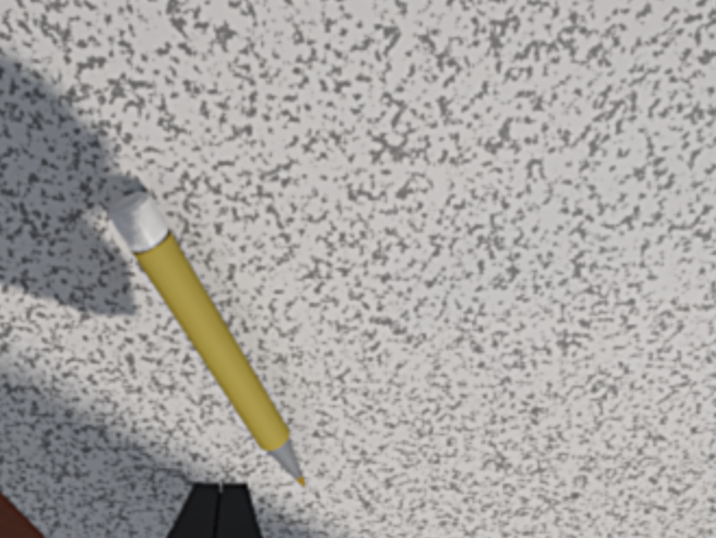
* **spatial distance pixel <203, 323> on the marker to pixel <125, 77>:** 2.4 in.
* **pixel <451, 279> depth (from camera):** 6.9 in.
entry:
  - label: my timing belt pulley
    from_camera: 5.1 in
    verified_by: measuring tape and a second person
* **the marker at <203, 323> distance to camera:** 6.5 in.
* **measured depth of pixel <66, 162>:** 6 in.
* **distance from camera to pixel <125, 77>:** 5.7 in.
